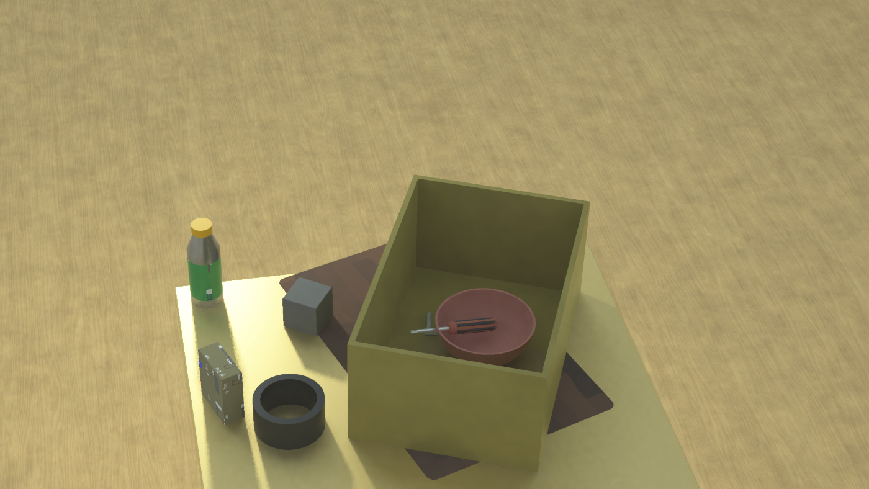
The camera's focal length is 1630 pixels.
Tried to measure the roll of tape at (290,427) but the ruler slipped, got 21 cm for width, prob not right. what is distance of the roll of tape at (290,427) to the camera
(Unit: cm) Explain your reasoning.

Actual size: about 9.5 cm
Edge pixels: (252, 411), (324, 411)
Size in the image = 324 - 252 = 72 px
Distance from the camera = focal length * actual size / size in the image = 1630 * 9.5 / 72 = 215.1 cm
